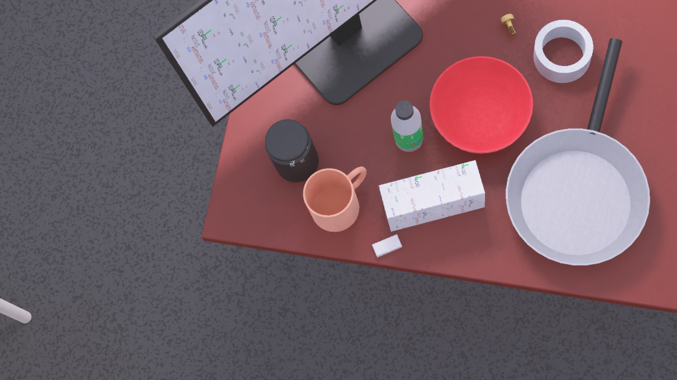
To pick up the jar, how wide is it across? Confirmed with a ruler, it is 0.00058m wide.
It looks closer to 0.08m, so I'd double-check that 0.00058m.
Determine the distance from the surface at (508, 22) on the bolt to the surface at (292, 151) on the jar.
0.47m
